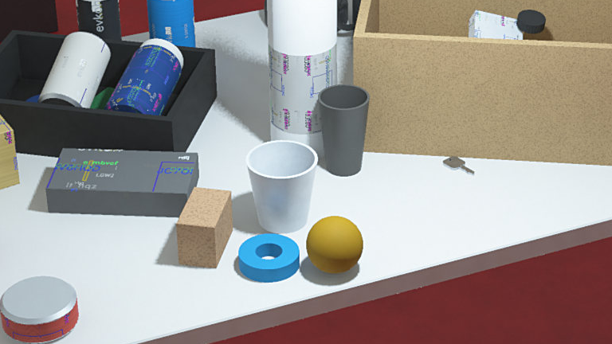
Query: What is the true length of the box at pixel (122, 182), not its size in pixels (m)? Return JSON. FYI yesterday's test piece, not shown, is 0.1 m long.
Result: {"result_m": 0.18}
